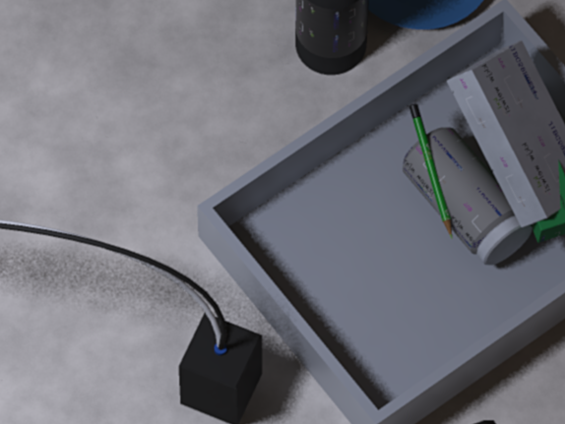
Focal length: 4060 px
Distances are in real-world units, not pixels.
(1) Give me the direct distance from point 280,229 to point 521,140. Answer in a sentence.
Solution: My estimate is 28 cm.
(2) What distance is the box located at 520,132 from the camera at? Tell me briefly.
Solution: Roughly 411 cm.
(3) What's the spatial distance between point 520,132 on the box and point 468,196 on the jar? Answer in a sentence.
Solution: They're about 9 cm apart.
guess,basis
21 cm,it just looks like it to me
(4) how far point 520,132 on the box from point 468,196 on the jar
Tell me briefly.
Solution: Approximately 9 cm.
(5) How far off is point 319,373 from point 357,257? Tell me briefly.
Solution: 15 cm or so.
